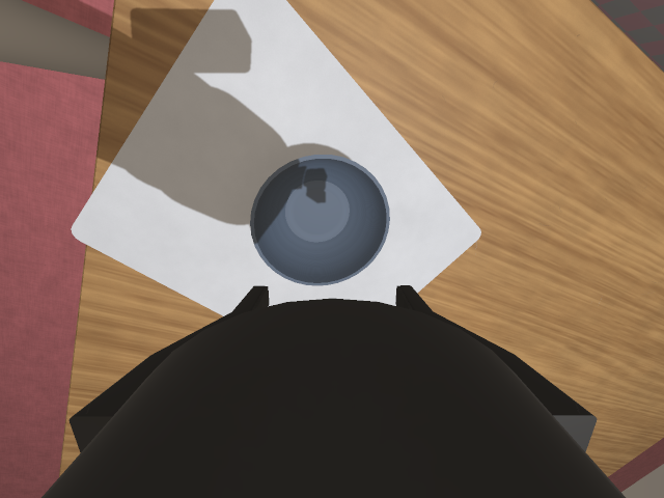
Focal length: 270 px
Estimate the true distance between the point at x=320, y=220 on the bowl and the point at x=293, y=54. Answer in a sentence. I'd say 5.3 inches.
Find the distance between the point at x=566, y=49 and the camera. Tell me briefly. Estimated at 9.3 inches.
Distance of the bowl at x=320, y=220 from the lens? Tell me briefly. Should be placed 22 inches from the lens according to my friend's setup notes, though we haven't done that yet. Around 10.5 inches.
